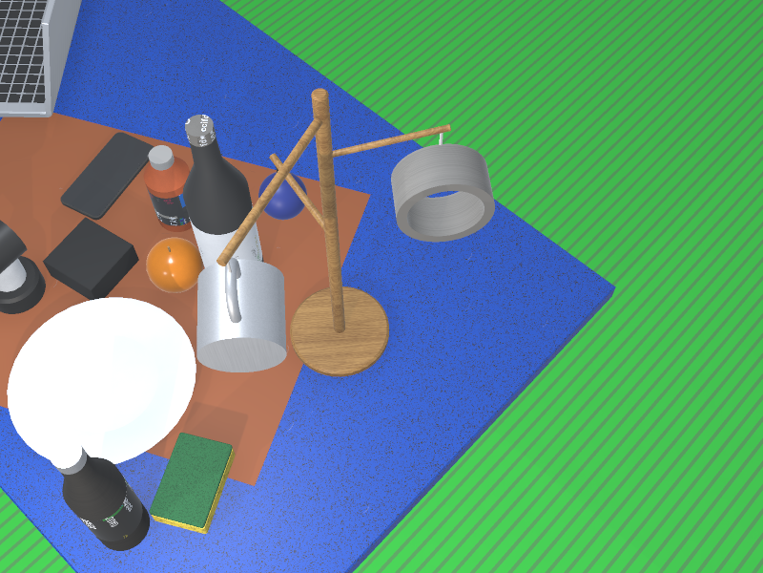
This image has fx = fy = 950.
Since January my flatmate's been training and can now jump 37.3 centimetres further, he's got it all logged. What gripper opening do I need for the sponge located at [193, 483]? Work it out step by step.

Depth ≈ 109.0 cm
Opposite edges: (164, 472), (221, 492)
Size in pixels = √((221 - 164)² + (492 - 472)²) = 60 px
Real size = depth × size in pixels / focal length = 109.0 × 60 / 950 = 6.9 cm
